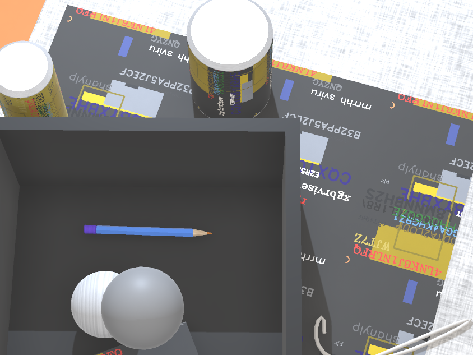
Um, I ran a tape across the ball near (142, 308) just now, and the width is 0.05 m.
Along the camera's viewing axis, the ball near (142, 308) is 0.803 m out.
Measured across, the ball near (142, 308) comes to 0.05 m.
